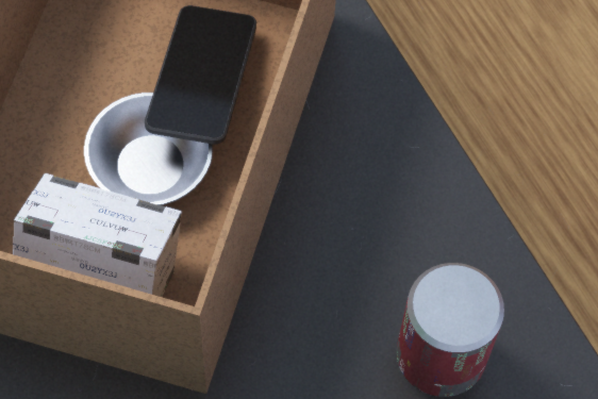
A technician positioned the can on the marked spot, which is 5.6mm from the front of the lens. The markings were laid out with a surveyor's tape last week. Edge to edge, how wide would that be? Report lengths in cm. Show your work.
5.6mm can't be right, so I'll go by the picture.
Distance from the camera ≈ 118.9 cm
Edge pixels: (404, 315), (493, 344)
Span in pixels = √((493 - 404)² + (344 - 315)²) = 94 px
Focal length ≈ 1560 px
Real span = distance from the camera × span in pixels / focal length = 118.9 × 94 / 1560 = 7.2 cm
